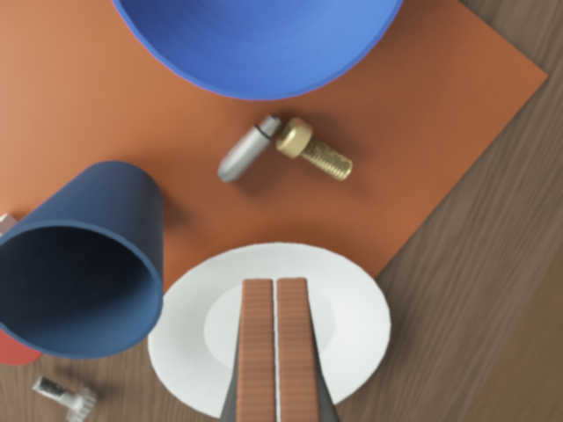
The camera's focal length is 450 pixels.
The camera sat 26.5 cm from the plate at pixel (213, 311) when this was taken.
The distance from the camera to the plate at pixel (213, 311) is 26.5 cm.
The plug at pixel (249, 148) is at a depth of 20.9 cm.
